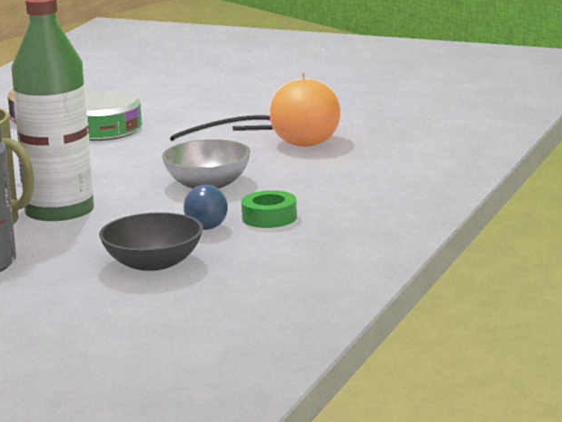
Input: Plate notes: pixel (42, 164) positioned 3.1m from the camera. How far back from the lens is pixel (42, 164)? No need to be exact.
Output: 3.1m
